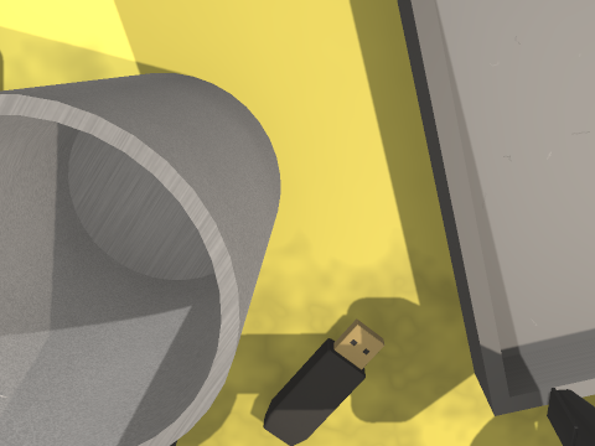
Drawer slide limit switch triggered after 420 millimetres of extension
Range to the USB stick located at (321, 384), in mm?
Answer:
184 millimetres
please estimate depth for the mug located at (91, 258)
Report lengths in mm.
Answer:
172 millimetres
